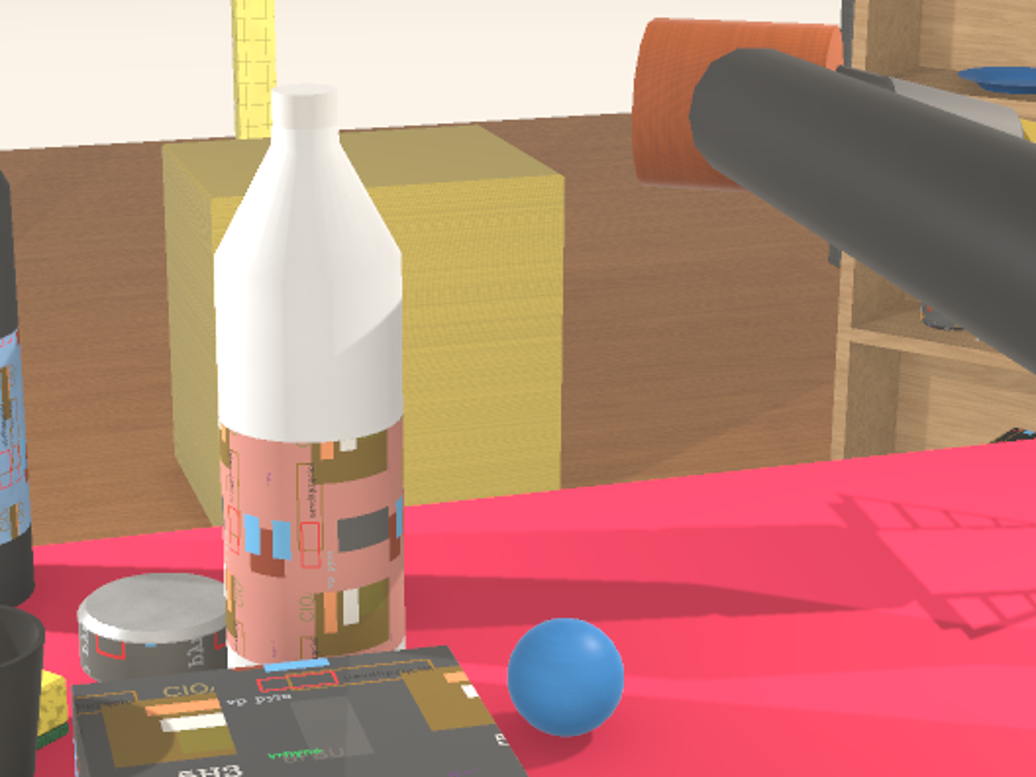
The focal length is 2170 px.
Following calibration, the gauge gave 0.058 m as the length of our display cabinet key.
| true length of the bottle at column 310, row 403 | 0.27 m |
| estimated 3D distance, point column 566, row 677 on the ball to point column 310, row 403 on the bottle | 0.179 m |
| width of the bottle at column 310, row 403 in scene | 0.085 m |
